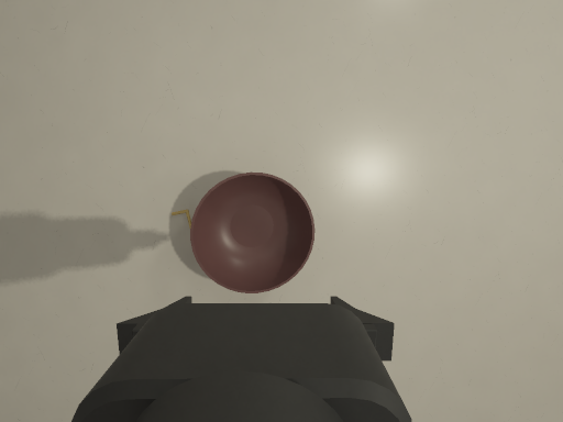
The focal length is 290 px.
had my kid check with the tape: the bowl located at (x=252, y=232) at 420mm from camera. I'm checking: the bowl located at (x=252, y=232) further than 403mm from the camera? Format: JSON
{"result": true}
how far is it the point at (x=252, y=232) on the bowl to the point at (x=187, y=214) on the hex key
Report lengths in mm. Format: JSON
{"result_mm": 94}
